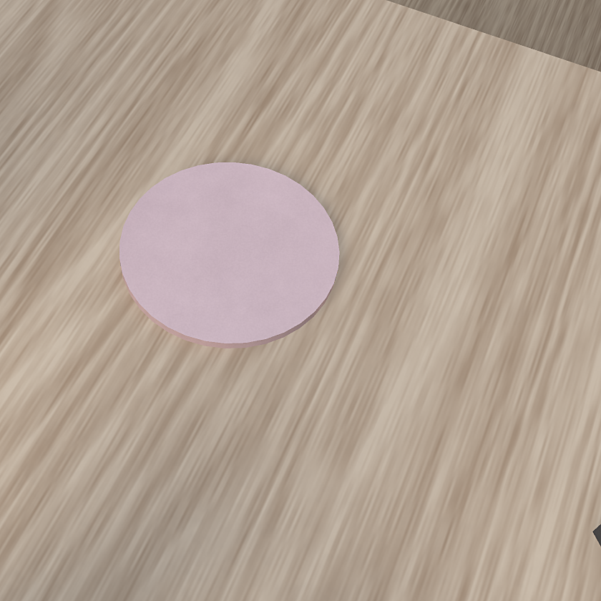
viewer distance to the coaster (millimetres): 386
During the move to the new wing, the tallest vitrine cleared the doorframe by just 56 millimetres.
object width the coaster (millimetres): 90
